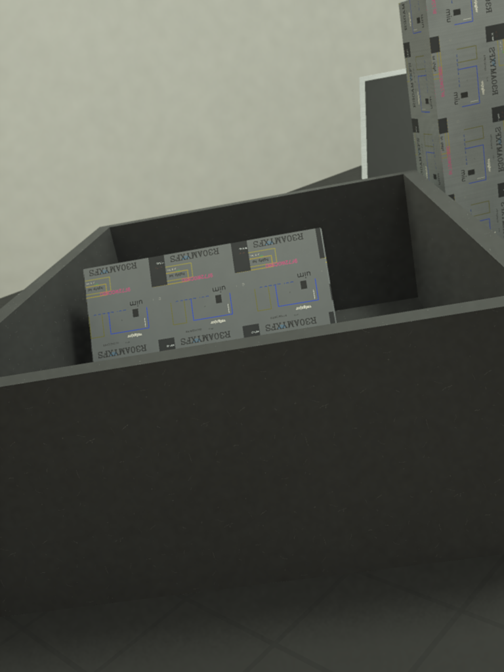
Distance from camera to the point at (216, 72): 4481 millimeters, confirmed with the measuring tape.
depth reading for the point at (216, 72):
4481 millimeters
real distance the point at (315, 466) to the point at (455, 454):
81 millimeters
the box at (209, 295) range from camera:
691 millimeters
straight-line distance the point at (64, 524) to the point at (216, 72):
4372 millimeters
